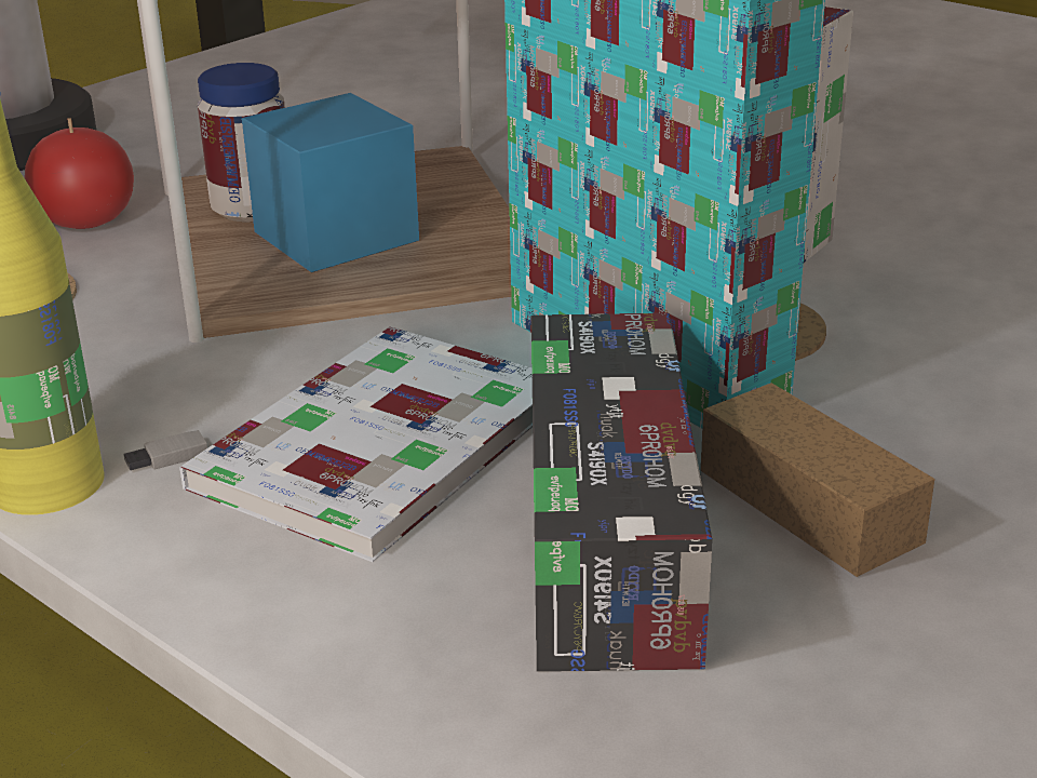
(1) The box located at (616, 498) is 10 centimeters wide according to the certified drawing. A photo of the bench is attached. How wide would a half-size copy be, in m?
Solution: 0.05
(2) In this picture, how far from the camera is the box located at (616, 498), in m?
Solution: 0.892
